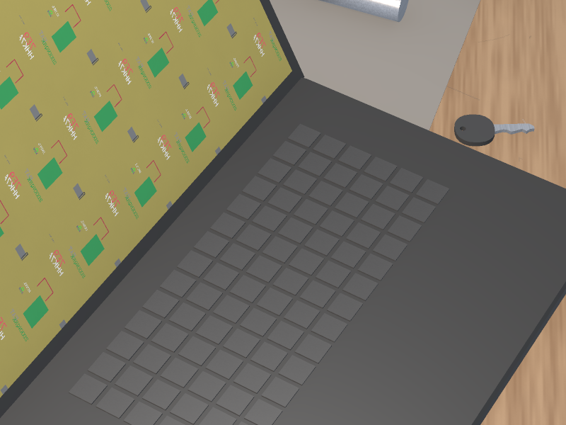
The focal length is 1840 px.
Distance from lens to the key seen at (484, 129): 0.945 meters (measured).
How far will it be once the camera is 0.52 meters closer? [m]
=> 0.425 meters
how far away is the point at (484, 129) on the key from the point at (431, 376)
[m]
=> 0.171 meters
